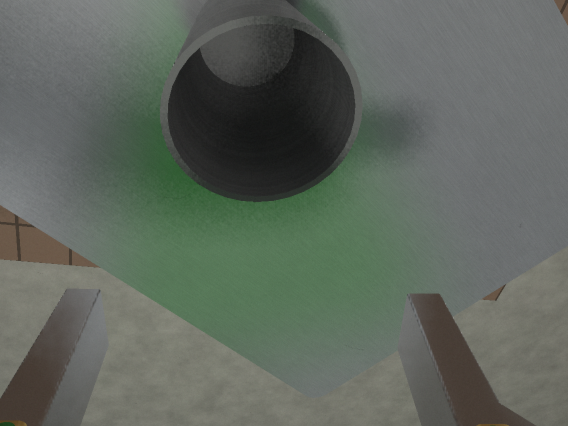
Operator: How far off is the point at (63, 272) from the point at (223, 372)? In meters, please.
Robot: 0.494 m
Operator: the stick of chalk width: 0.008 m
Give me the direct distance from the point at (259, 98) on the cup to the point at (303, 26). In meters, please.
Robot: 0.101 m
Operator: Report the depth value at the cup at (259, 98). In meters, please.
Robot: 0.303 m
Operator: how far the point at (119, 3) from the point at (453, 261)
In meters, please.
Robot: 0.29 m
